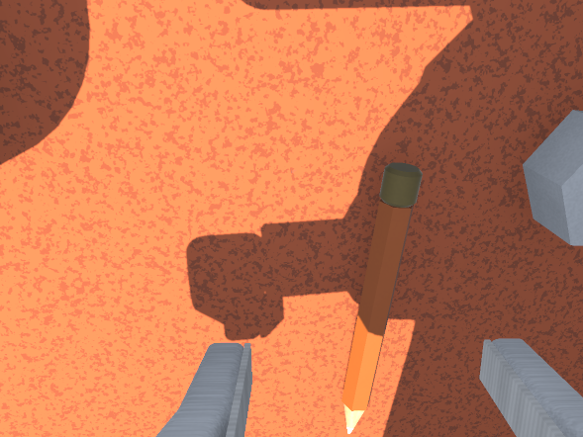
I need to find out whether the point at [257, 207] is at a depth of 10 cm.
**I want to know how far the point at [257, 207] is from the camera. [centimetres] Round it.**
12

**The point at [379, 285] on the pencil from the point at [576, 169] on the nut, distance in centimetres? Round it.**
6

